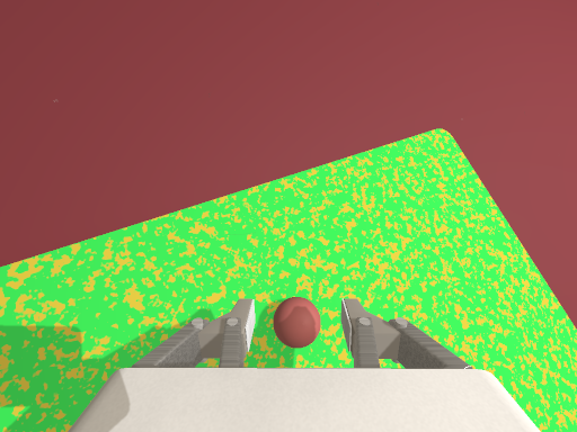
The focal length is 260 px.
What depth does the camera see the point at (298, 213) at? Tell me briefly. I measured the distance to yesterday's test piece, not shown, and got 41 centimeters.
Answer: The range from the camera to the point at (298, 213) is 20 centimeters.
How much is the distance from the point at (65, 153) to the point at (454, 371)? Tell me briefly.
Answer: The Euclidean distance from the point at (65, 153) to the point at (454, 371) measures 24 centimeters.
